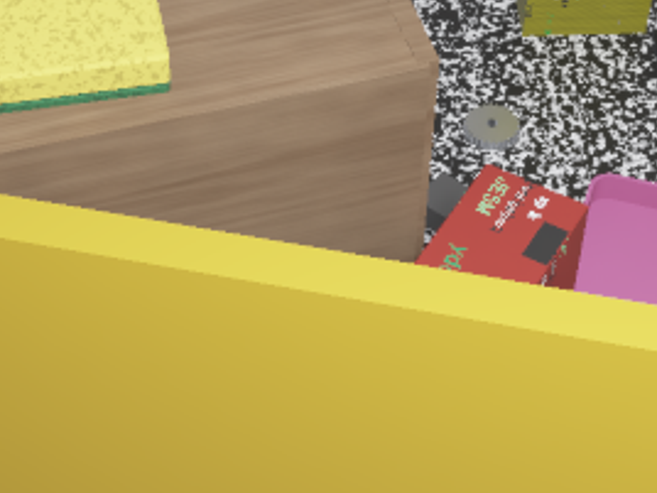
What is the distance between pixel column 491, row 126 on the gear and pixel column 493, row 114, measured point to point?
About 0.9 cm
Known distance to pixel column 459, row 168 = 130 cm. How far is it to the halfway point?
65 cm
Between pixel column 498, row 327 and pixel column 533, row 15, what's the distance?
About 75.9 cm
